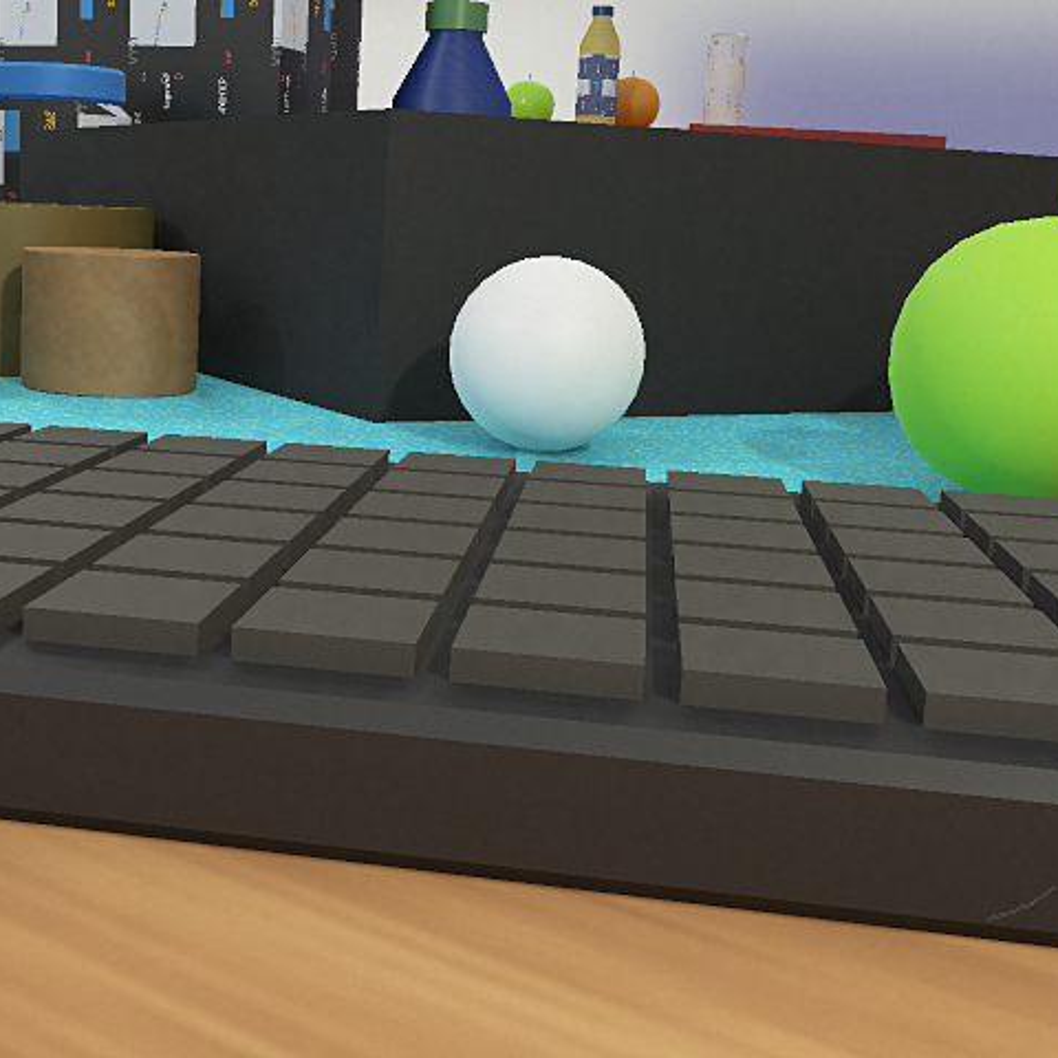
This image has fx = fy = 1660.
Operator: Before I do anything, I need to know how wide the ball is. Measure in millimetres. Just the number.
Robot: 41
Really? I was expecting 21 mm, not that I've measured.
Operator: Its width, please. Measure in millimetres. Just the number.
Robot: 41
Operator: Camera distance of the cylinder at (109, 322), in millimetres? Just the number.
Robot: 430
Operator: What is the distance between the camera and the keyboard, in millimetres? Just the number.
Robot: 142
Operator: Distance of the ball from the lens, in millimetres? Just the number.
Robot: 347
